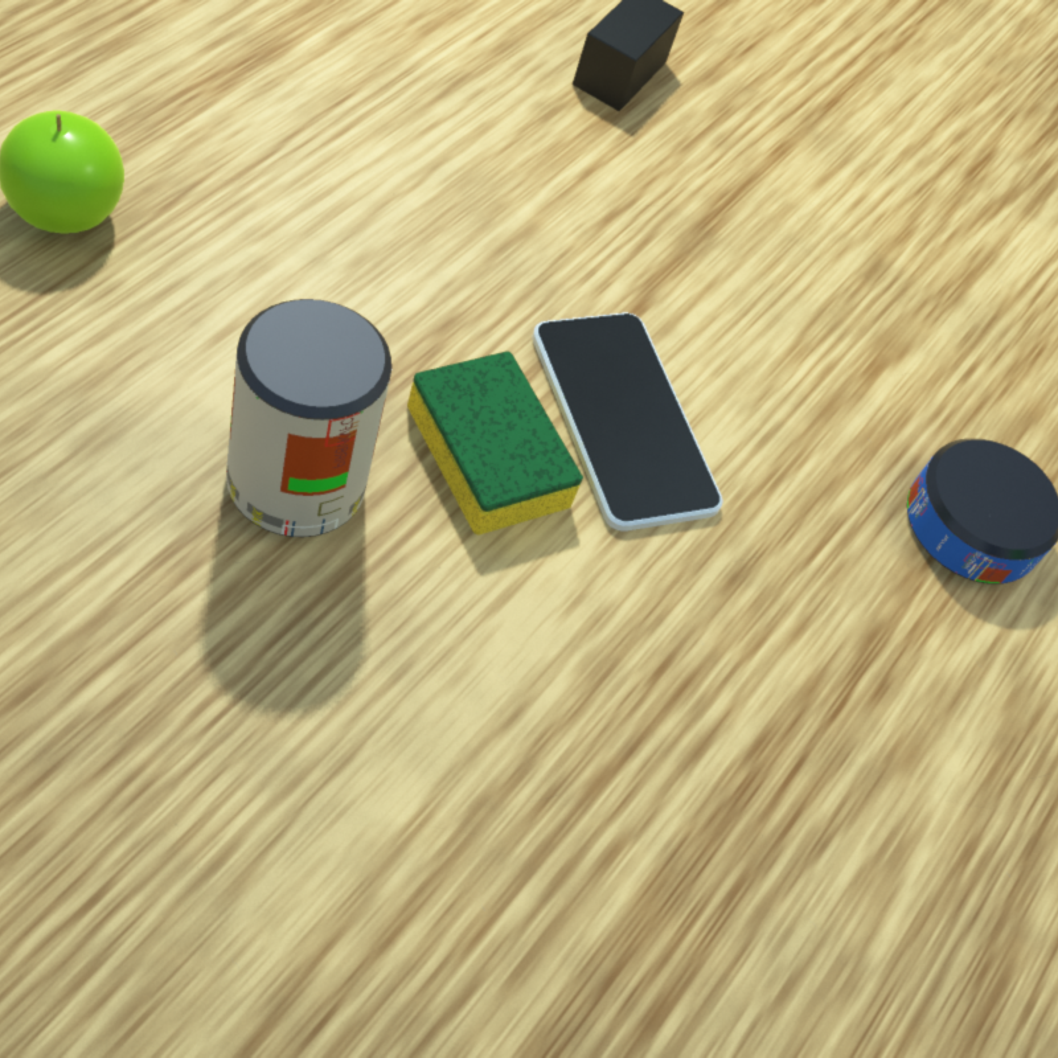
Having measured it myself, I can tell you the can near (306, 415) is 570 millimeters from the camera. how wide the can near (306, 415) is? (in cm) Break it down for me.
Distance from the camera ≈ 57.0 cm (as stated)
Edge pixels: (232, 411), (378, 424)
Size in the image = √((378 − 232)² + (424 − 411)²) = 147 px
Focal length ≈ 1490 px
Real size = distance from the camera × size in the image ÷ focal length = 57.0 × 147 ÷ 1490 = 5.6 cm
